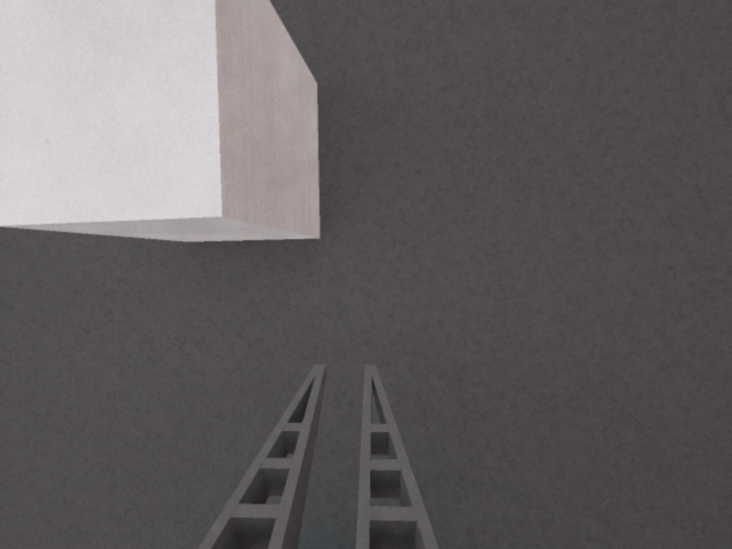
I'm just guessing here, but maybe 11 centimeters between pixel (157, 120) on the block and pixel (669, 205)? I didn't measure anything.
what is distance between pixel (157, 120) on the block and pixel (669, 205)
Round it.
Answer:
15 centimeters
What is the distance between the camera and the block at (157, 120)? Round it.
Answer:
6 centimeters
